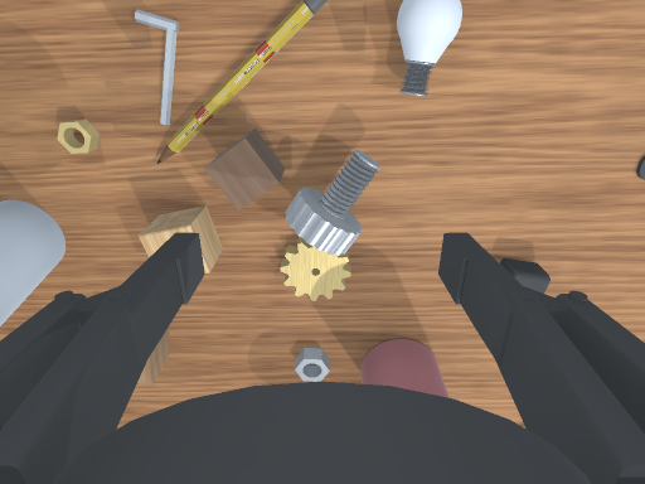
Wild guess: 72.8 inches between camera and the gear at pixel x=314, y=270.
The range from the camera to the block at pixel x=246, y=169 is 8.7 inches.
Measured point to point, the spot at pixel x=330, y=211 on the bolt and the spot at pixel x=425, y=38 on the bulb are 4.1 inches apart.
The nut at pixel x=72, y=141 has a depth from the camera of 9.5 inches.
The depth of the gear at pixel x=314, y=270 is 11.1 inches.
